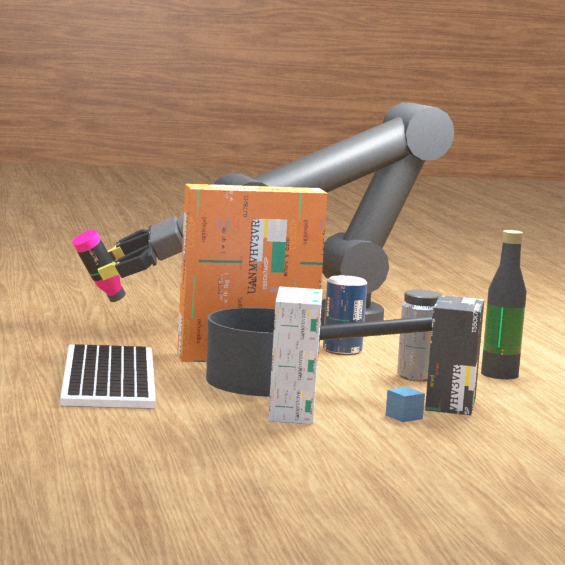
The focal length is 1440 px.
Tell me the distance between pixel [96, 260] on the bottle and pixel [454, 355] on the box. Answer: roughly 66 centimetres
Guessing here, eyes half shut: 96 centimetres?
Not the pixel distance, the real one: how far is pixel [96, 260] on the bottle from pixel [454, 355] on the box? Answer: roughly 66 centimetres
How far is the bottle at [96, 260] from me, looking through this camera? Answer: roughly 238 centimetres
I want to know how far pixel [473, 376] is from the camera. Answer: roughly 204 centimetres
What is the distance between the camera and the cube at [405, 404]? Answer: roughly 200 centimetres
